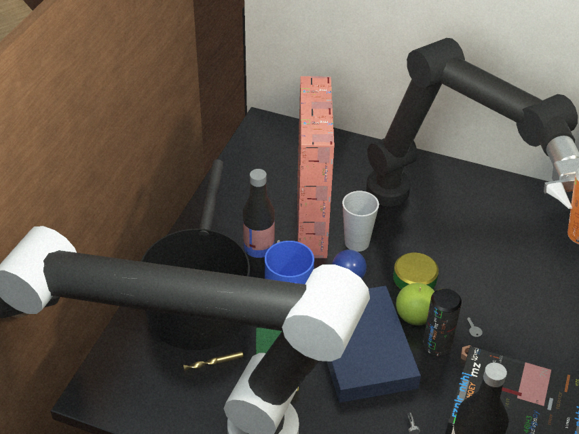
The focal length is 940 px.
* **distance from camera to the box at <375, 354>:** 166cm
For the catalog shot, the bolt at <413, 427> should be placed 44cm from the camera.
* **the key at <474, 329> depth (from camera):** 175cm
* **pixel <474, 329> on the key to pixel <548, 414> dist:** 24cm
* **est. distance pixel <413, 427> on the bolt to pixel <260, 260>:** 45cm
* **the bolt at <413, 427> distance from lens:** 158cm
